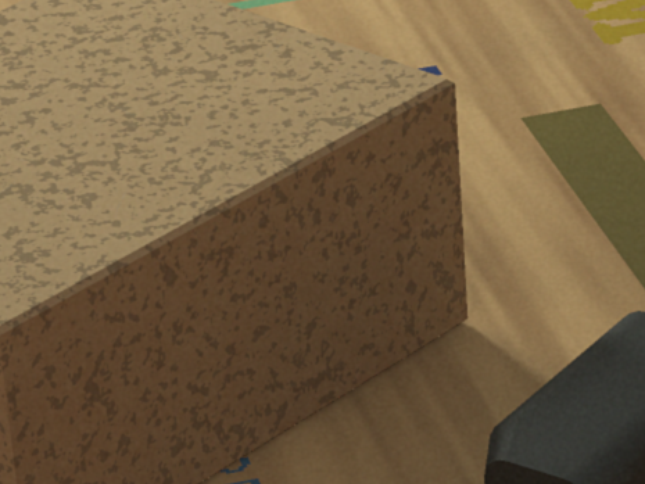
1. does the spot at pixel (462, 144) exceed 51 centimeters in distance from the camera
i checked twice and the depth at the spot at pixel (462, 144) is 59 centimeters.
yes
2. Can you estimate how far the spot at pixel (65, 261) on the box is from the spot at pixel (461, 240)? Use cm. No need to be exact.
7 centimeters
